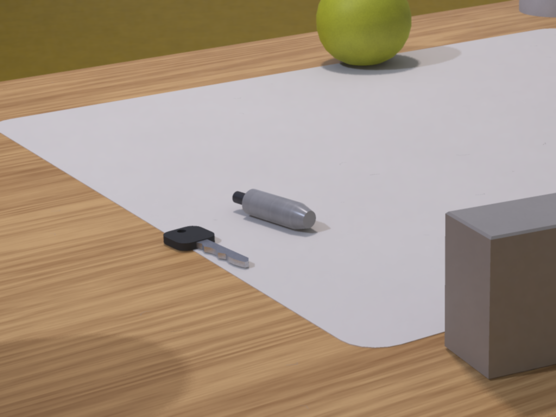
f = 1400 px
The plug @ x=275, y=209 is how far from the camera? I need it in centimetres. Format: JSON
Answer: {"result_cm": 60.6}
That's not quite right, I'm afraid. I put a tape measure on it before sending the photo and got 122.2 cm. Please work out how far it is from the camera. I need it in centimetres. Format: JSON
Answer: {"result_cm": 122.2}
